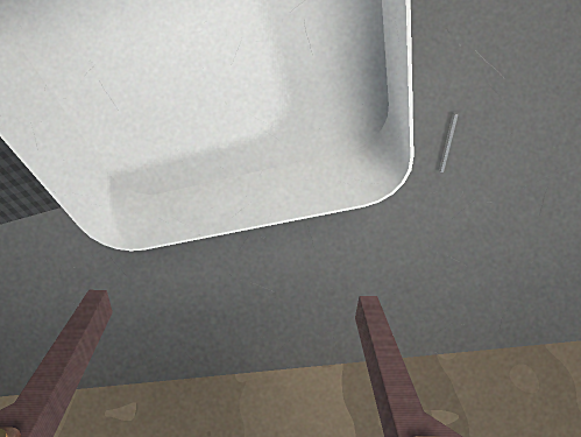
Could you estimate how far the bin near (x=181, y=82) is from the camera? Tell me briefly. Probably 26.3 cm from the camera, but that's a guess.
The bin near (x=181, y=82) sits about 32.7 cm away.
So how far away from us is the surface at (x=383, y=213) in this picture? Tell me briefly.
It's about 44.1 cm away.
